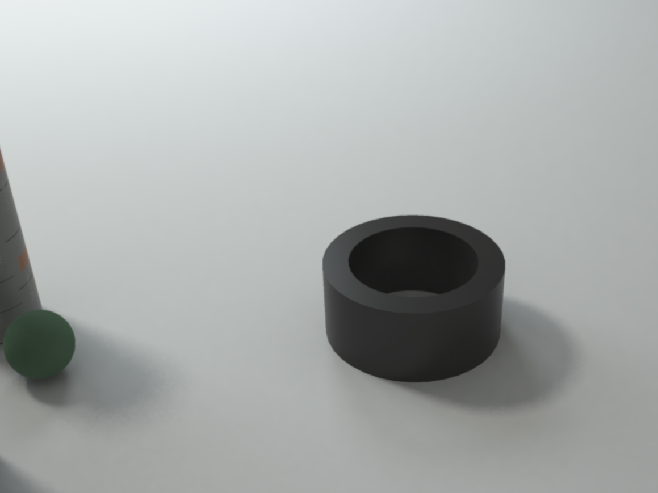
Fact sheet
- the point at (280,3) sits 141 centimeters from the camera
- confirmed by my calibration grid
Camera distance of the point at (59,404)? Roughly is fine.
61 centimeters.
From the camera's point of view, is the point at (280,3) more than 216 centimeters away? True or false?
False.
